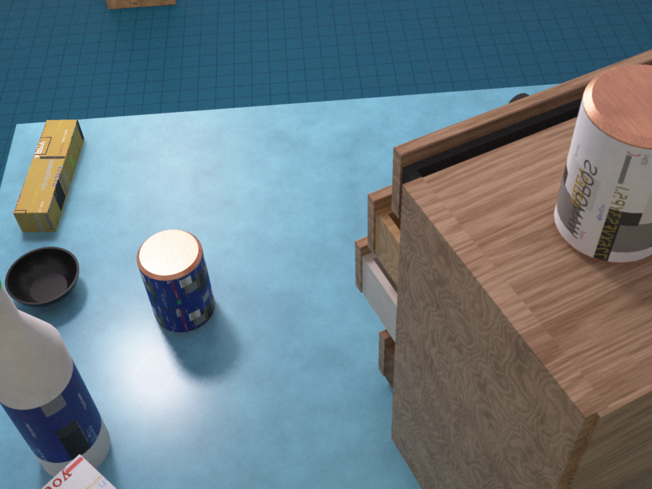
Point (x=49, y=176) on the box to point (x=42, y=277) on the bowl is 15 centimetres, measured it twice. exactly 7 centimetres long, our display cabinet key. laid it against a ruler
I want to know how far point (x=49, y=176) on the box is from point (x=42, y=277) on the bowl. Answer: 15 centimetres
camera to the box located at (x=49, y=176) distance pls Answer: 113.2 centimetres
